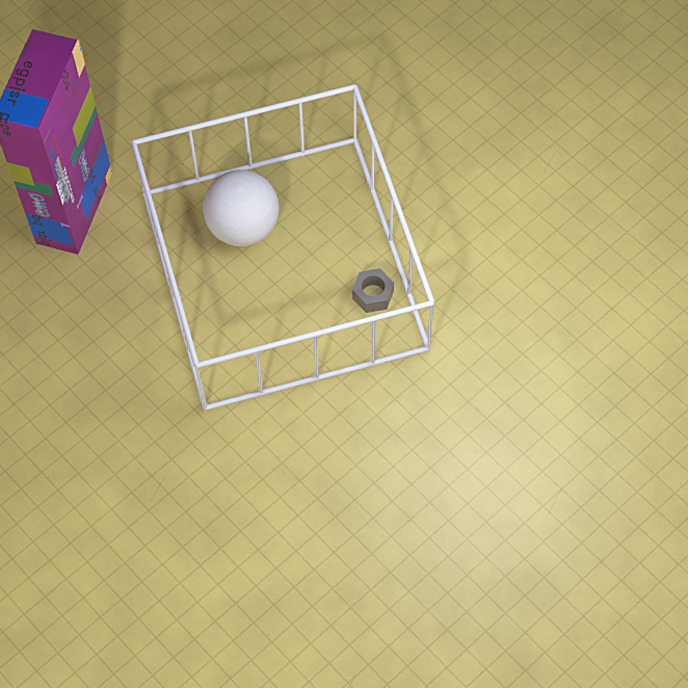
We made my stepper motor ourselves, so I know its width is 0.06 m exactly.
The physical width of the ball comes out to 0.07 m.
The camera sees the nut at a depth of 1.41 m.
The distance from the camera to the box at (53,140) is 1.3 m.
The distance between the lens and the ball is 1.39 m.
